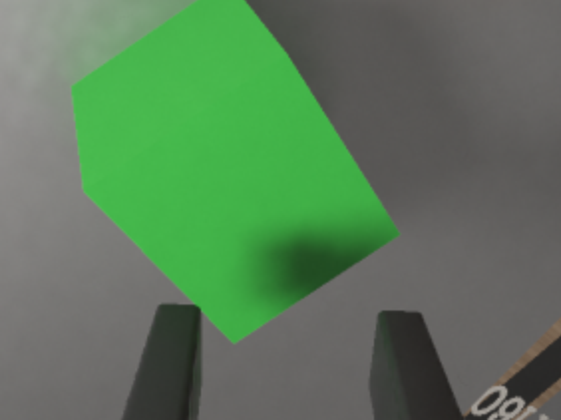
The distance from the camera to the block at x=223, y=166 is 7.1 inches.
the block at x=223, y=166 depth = 7.1 inches
